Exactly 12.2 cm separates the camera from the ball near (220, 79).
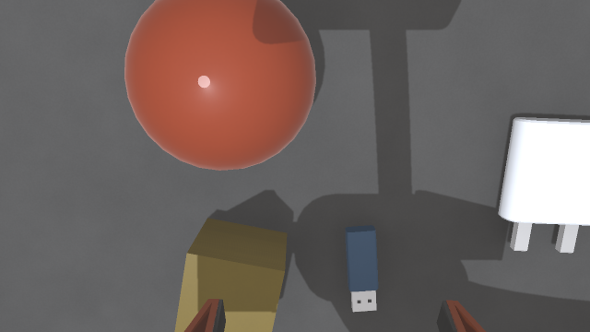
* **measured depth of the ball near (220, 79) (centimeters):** 12.2
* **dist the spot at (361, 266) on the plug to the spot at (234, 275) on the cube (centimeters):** 6.6
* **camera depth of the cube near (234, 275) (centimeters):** 16.8
